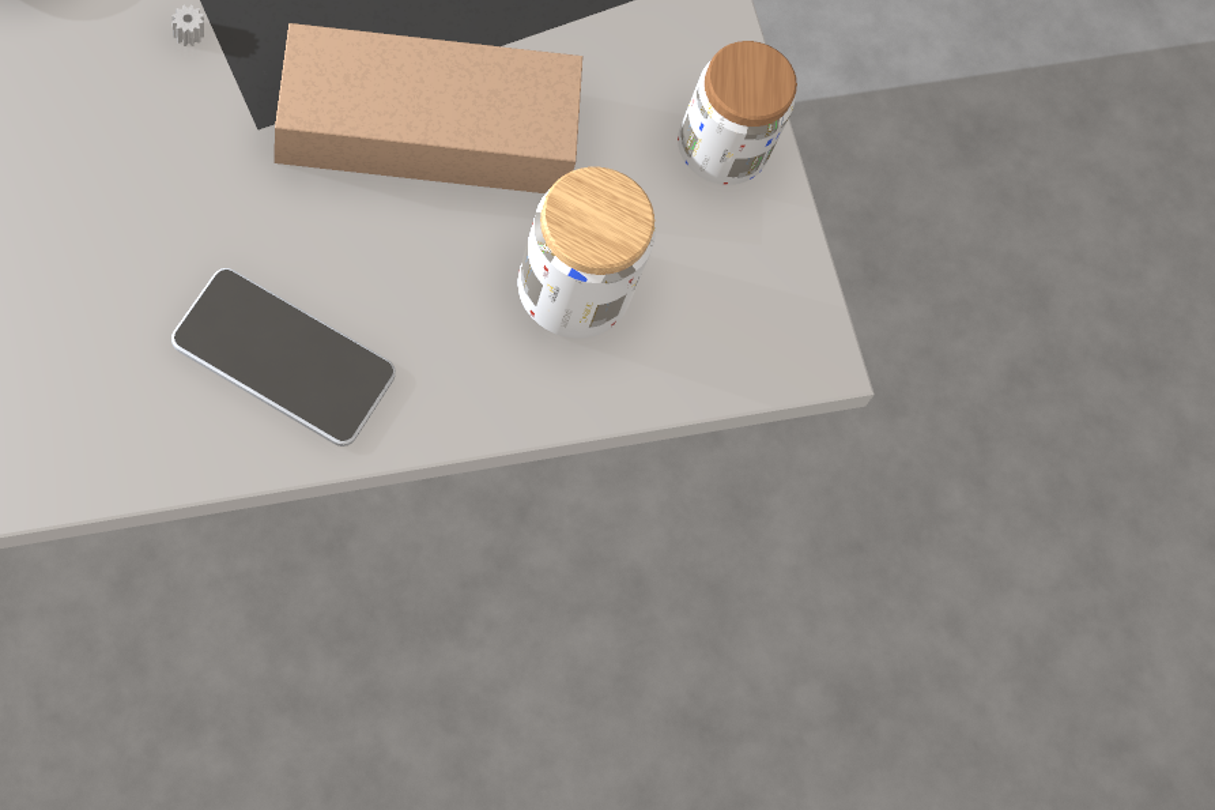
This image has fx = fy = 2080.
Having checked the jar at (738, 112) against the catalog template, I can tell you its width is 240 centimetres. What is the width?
240 centimetres can't be right. It looks like about 7 centimetres.
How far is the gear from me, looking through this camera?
167 centimetres
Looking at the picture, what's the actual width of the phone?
8 centimetres
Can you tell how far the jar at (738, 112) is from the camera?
156 centimetres
